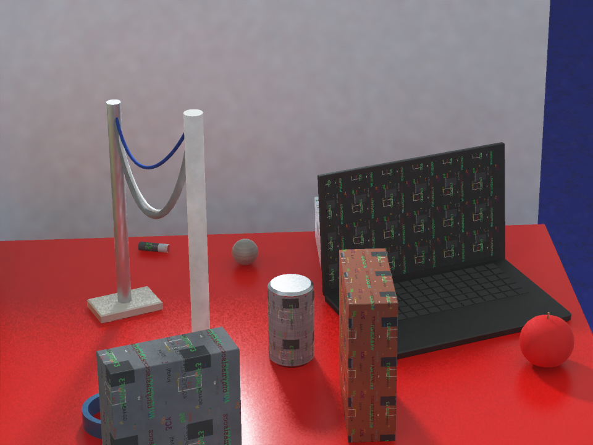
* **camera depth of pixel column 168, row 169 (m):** 2.96
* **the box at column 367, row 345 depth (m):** 2.24
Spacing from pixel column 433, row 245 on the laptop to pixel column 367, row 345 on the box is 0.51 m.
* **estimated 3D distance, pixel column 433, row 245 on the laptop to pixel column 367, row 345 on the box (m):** 0.51
